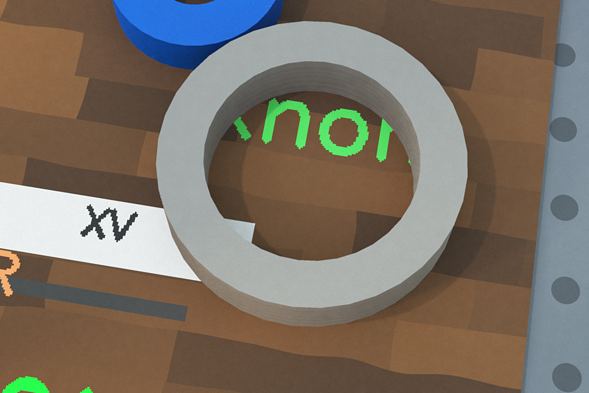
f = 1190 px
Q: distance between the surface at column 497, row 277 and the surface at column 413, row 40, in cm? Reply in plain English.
Looks like 9.9 centimetres.

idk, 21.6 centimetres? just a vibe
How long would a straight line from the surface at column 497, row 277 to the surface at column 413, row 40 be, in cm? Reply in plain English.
I get 9.9 centimetres.

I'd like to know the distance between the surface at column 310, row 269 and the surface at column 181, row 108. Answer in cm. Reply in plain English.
It's about 7.5 centimetres.

